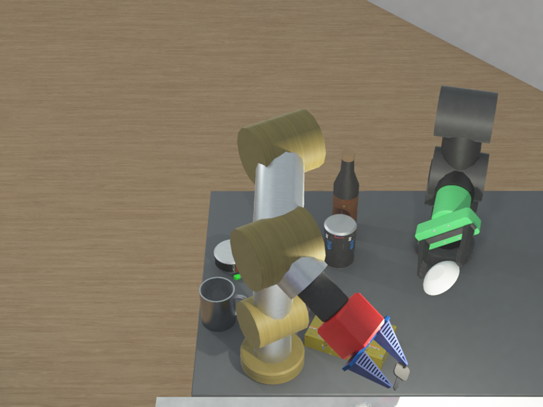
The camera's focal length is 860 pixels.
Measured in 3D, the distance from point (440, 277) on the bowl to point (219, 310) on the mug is 0.47 meters.
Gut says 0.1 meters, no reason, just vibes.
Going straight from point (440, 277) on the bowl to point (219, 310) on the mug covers 0.47 meters.
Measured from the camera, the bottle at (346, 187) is 1.99 meters away.
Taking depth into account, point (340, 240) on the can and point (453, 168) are 0.3 meters apart.
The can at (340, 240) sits 1.94 meters from the camera.
